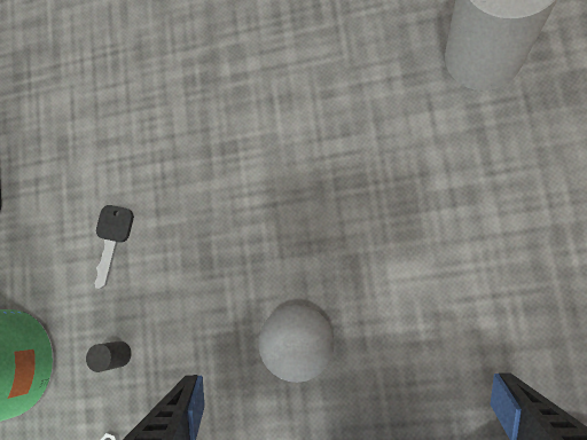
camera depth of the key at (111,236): 31.8 centimeters
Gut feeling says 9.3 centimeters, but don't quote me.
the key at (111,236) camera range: 31.8 centimeters
